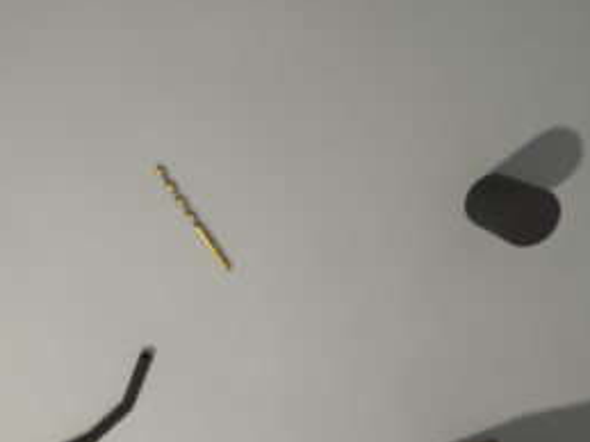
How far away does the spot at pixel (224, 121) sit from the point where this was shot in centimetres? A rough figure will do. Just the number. 27
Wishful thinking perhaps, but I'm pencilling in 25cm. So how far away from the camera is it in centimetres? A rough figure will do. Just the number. 27
